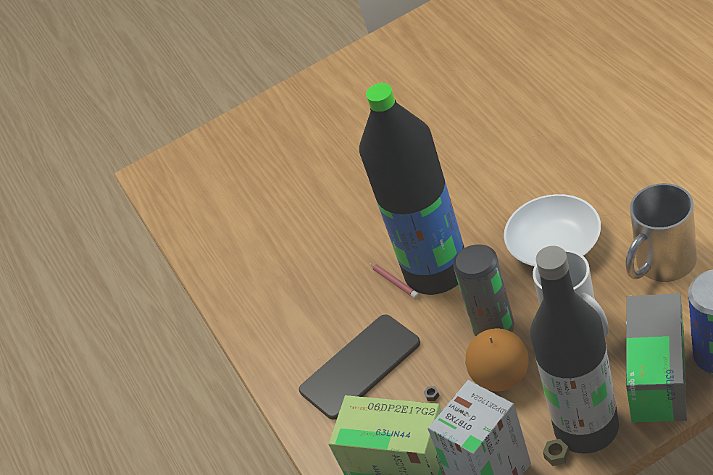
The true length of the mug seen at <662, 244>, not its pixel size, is 0.12 metres.
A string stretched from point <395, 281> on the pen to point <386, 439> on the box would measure 0.3 metres.
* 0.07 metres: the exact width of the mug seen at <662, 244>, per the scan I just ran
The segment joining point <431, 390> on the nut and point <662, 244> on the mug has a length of 0.31 metres.
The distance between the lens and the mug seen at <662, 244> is 1.37 metres.
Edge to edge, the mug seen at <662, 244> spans 0.07 metres.
